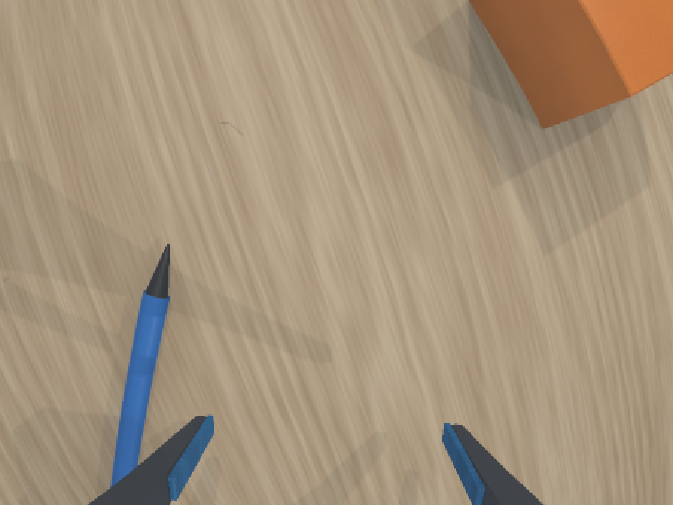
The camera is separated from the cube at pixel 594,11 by 99 mm.
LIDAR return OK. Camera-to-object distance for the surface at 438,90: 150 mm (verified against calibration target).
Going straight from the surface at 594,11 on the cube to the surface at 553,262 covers 86 mm.
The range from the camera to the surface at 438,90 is 150 mm.
